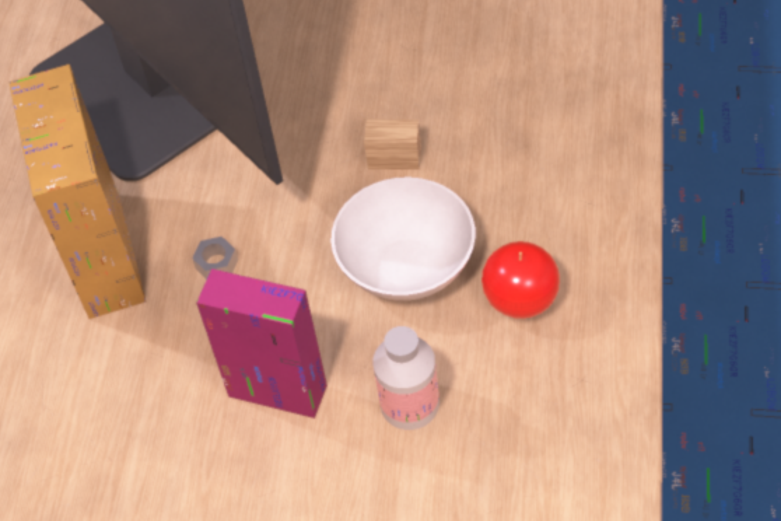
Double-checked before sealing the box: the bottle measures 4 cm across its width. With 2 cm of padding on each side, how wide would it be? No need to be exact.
8 cm
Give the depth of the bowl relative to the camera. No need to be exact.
112 cm
